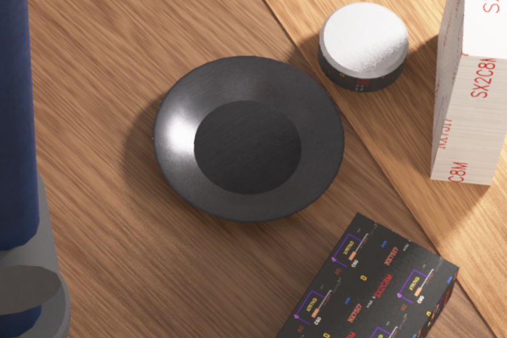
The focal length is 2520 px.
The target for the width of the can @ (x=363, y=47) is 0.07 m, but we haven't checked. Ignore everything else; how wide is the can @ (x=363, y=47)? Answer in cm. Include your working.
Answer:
Distance from the camera ≈ 236.8 cm
Edges: (319, 40), (406, 54)
Apparent size = √((406 − 319)² + (54 − 40)²) = 88 px
Actual size = distance from the camera × apparent size ÷ focal length = 236.8 × 88 ÷ 2520 = 8.3 cm
